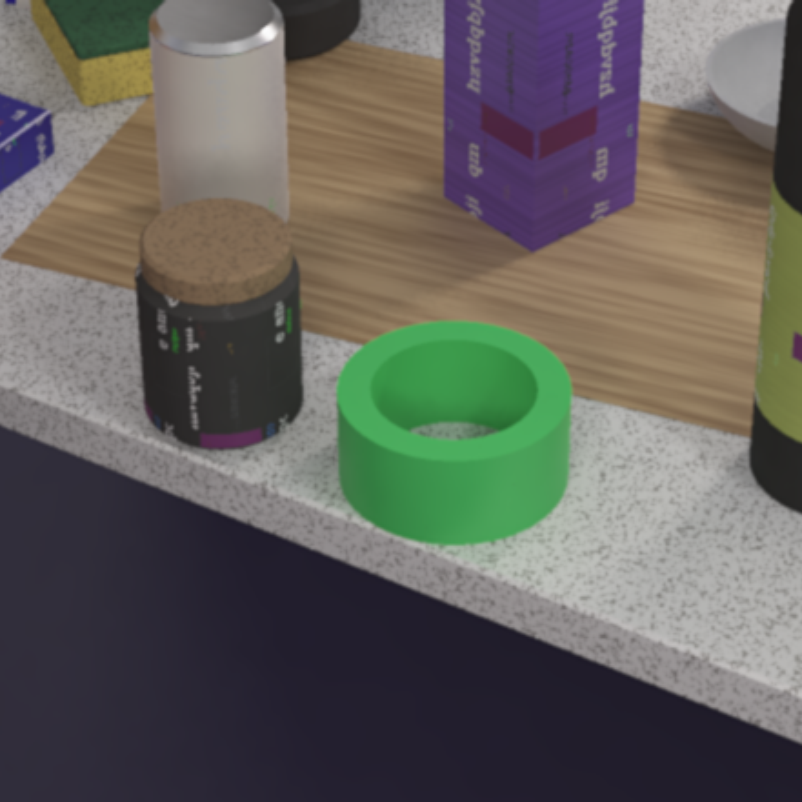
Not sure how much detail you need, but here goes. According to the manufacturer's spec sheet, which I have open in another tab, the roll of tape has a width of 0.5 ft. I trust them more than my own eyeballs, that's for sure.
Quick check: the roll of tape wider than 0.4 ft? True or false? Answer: true
